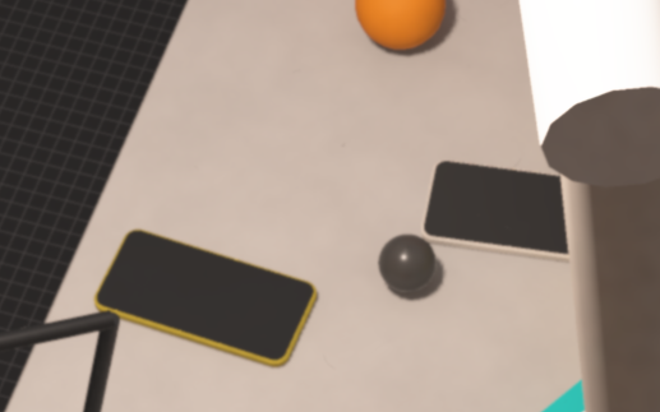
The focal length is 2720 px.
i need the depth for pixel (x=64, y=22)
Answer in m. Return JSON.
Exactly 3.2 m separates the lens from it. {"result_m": 3.2}
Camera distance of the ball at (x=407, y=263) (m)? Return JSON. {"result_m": 1.95}
